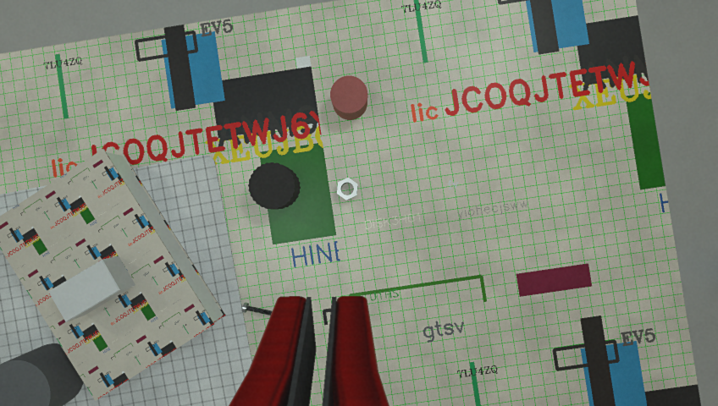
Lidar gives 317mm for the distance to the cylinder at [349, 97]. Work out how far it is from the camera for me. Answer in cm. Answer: That's 31.7 cm.
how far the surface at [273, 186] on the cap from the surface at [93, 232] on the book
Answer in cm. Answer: Straight line: 16.9 cm.
